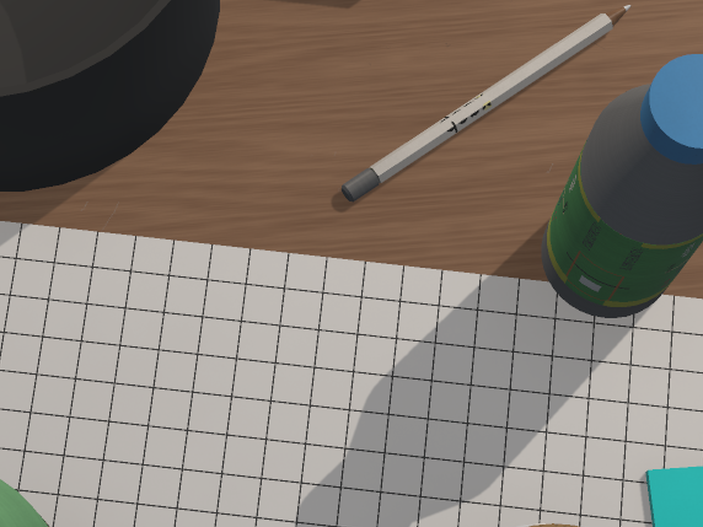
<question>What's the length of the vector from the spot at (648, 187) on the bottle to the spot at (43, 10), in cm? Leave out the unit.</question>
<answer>26.2</answer>
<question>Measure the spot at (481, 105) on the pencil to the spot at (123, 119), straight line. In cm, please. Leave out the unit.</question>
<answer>13.8</answer>
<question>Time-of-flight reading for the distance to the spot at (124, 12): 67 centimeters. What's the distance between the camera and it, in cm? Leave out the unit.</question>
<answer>67</answer>
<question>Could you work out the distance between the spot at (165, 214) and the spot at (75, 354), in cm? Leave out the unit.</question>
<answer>6.4</answer>
